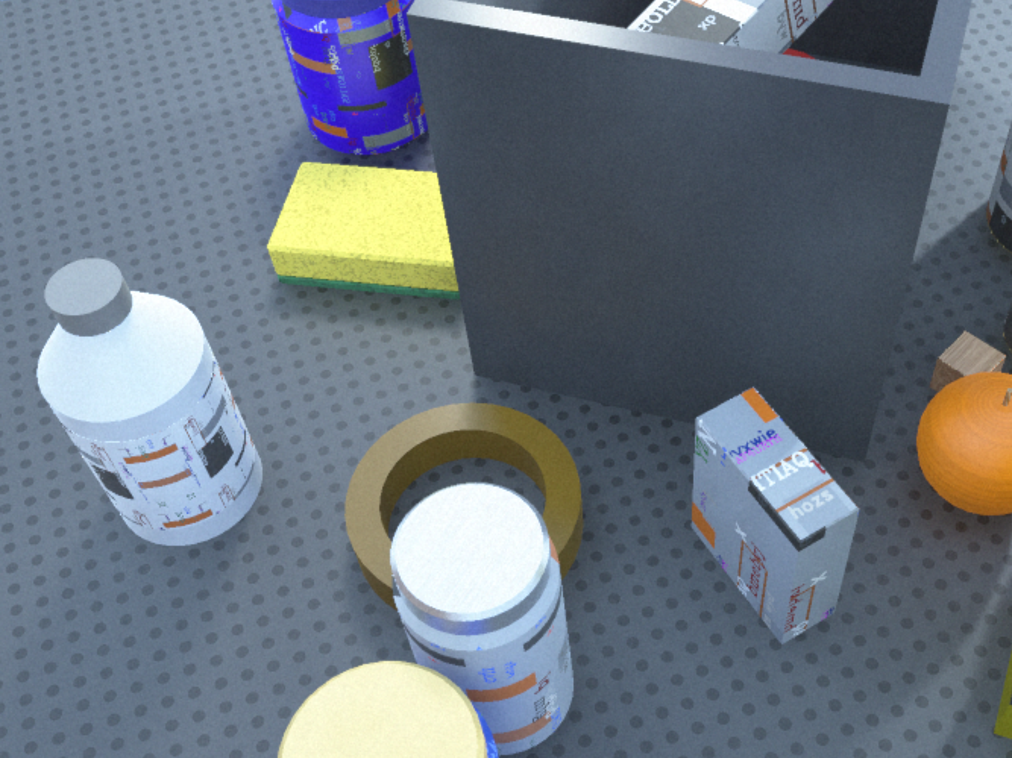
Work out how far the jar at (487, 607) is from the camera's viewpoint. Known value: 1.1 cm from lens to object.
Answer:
1.1 cm can't be right. It looks like about 43.6 cm.
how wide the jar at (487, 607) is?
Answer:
5.8 cm
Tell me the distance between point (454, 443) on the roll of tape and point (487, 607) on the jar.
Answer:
18.6 cm
